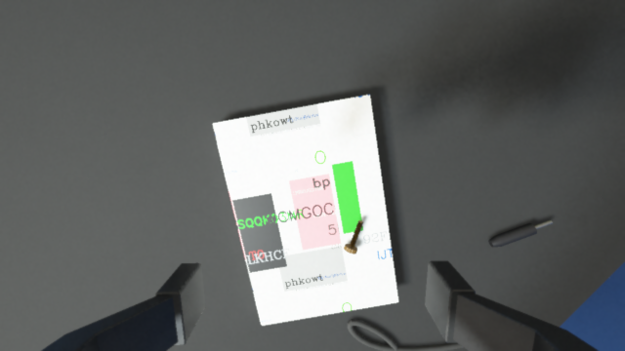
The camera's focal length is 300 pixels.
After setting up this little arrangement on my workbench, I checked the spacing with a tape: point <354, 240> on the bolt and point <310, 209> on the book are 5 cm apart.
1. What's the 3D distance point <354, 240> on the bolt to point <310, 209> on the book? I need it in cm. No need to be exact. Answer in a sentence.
The segment joining point <354, 240> on the bolt and point <310, 209> on the book has a length of 5 cm.
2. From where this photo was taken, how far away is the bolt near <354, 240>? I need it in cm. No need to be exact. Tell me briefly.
The scene depth at the bolt near <354, 240> is 28 cm.
